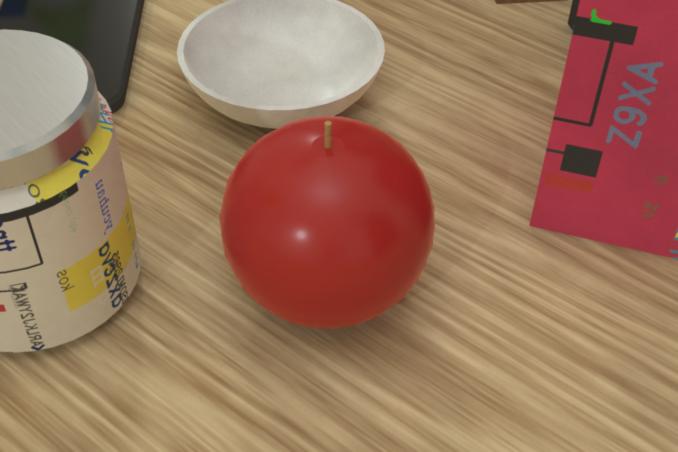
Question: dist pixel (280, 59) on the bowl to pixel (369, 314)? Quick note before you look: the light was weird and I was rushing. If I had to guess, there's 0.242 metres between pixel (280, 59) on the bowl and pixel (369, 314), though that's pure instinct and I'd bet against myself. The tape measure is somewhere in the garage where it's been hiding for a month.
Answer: 0.193 metres

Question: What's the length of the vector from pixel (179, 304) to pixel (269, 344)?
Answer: 0.042 metres

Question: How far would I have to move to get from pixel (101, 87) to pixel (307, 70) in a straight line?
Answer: 0.103 metres

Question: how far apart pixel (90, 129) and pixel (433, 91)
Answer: 0.209 metres

